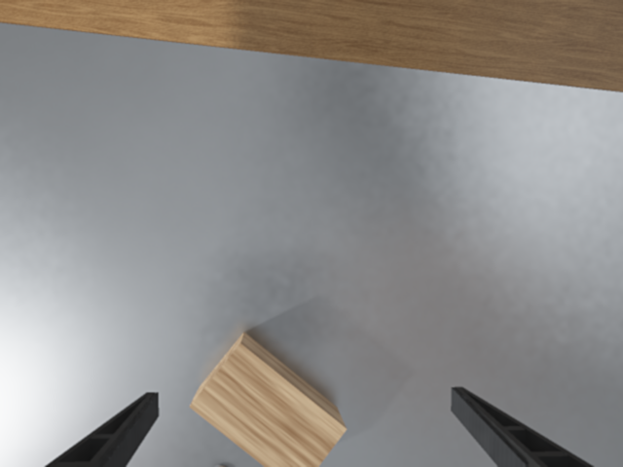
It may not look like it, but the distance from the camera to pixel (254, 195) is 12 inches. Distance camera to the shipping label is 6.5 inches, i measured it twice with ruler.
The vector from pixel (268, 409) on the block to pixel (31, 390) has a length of 7.8 inches.
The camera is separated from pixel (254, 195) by 12 inches.
